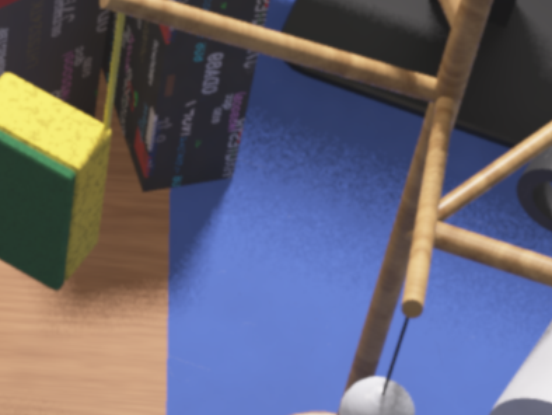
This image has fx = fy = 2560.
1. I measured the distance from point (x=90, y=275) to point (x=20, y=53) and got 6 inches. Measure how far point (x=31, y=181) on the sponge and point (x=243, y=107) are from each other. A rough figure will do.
17 inches
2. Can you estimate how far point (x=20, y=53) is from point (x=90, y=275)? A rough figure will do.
6 inches
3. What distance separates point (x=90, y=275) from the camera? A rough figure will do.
65 inches
